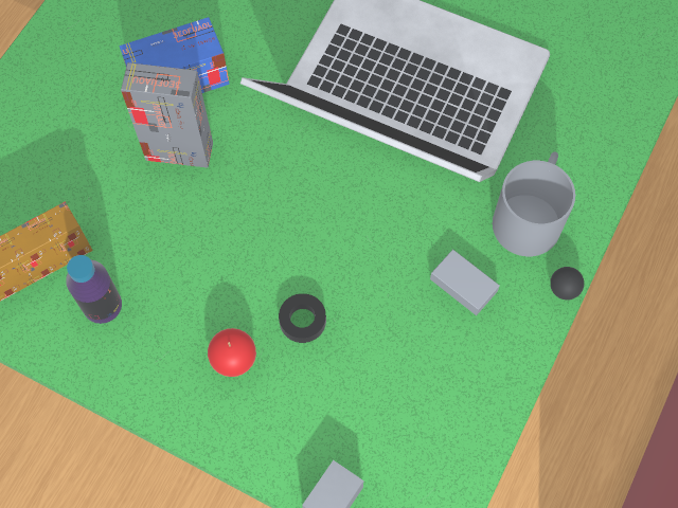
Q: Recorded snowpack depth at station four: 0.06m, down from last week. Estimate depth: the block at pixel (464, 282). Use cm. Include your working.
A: True size ~ 4.9 cm
Edge pixels: (452, 297), (476, 267)
Size in pixels = sqrt((476 - 452)**2 + (297 - 267)**2) = 38 px
Focal length ~ 1080 px
Depth = focal length * true size / size in pixels = 1080 * 4.9 / 38 = 139.3 cm
